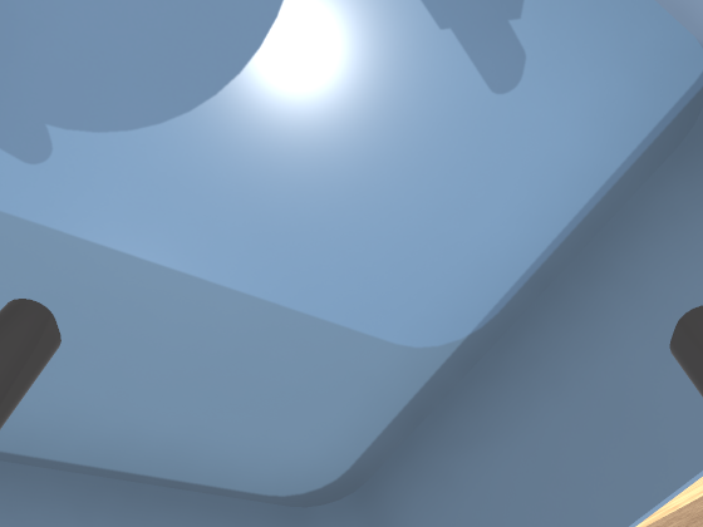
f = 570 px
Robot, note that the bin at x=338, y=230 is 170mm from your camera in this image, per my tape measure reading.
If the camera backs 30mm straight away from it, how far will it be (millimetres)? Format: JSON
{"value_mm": 200}
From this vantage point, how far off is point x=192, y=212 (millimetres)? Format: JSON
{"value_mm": 157}
